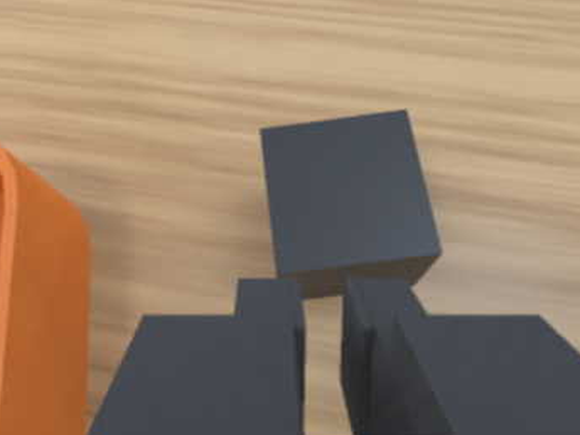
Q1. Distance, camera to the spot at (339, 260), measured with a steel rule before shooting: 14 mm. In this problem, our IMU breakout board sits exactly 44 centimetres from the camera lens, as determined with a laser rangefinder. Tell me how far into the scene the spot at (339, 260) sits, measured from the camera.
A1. About 14.3 centimetres, going by the photo. Is 14 mm a typo?

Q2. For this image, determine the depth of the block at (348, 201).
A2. About 14.9 centimetres

